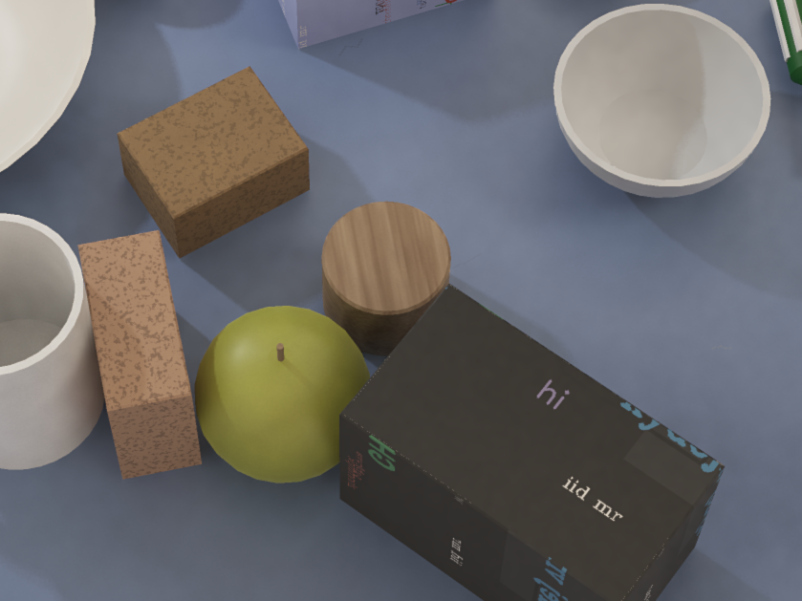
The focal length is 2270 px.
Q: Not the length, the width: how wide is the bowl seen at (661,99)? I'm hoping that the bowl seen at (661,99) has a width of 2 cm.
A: 8.6 cm.
